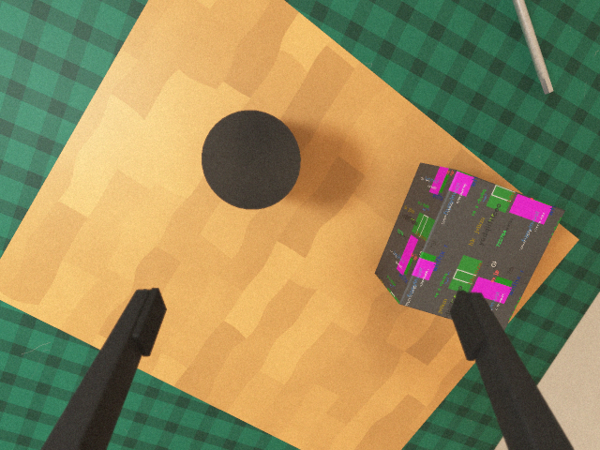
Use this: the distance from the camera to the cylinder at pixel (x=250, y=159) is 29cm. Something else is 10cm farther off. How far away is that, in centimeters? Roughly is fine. That comes to 39cm.
